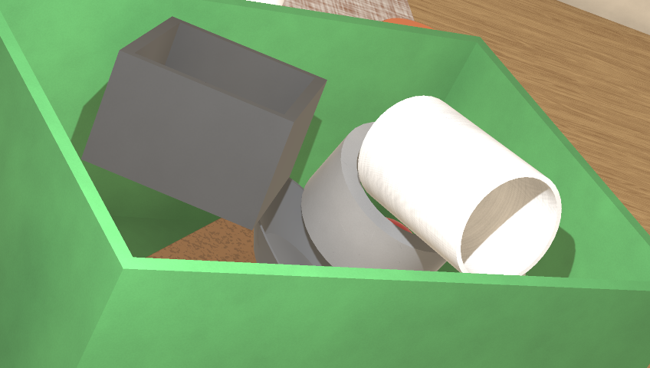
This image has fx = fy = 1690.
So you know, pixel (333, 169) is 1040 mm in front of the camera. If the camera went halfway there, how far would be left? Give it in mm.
520 millimetres.
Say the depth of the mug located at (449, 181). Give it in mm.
948 millimetres.
